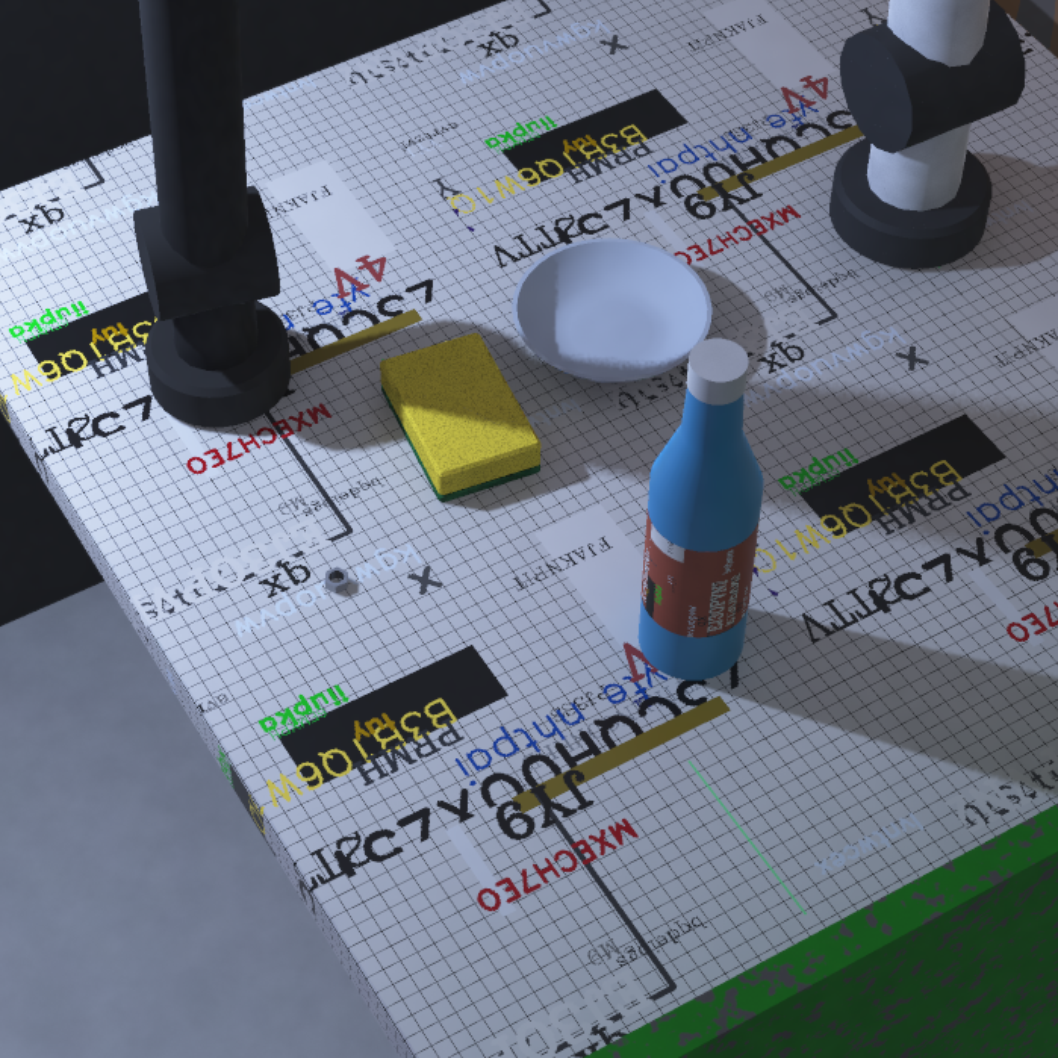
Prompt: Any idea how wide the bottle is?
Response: 6 cm

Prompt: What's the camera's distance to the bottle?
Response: 134 cm

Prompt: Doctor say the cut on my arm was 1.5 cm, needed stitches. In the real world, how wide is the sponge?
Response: 7 cm

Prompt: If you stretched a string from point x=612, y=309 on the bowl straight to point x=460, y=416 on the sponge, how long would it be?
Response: 15 cm

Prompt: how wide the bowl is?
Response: 12 cm

